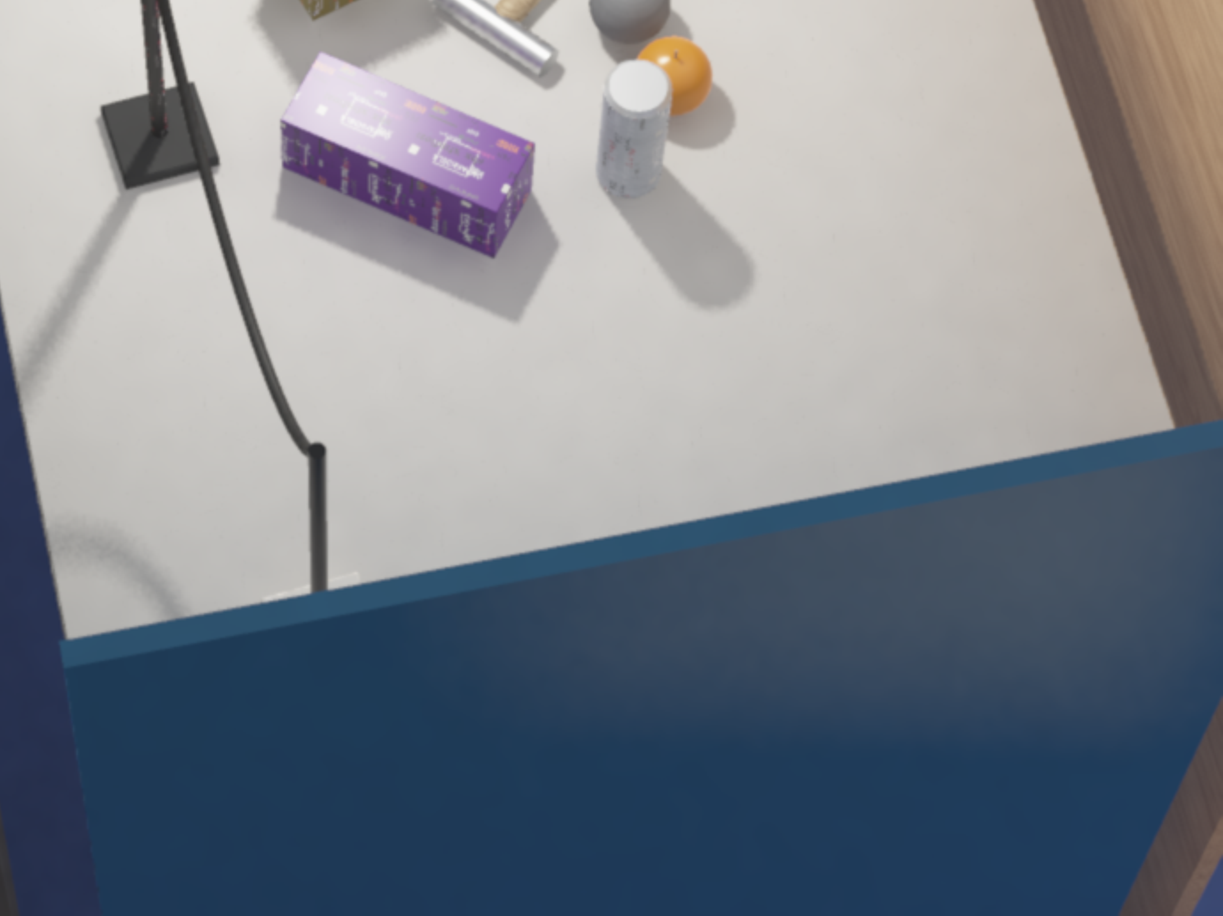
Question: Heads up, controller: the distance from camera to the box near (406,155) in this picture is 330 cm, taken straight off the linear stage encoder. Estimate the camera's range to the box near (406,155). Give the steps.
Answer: Distance = 330.0 cm (given)
No estimate is needed, so the answer is 330.0 cm.
